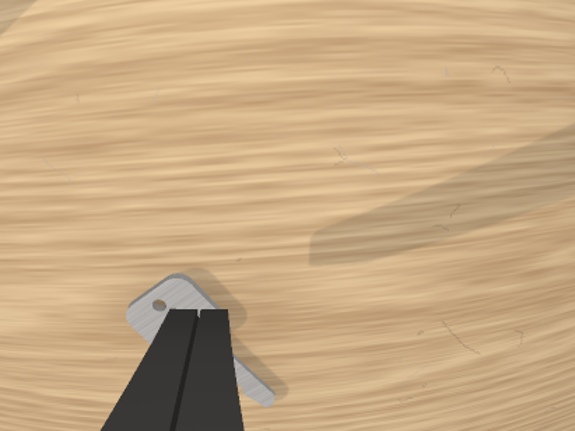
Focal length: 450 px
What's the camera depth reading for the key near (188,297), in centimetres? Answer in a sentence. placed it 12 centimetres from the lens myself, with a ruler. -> The range from the camera to the key near (188,297) is 12 centimeters.
